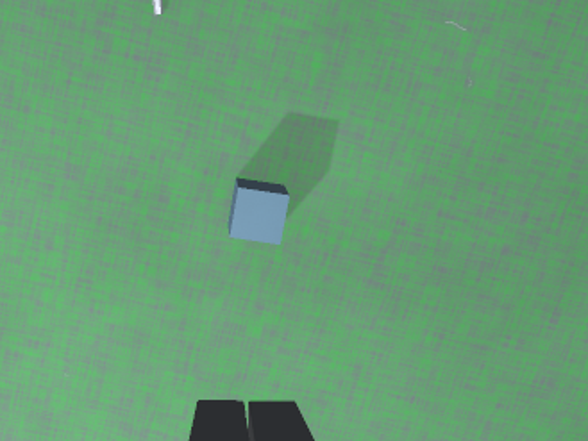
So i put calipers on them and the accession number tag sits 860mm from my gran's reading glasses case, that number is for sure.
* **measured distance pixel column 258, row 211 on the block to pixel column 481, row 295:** 112mm.
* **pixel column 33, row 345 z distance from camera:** 332mm.
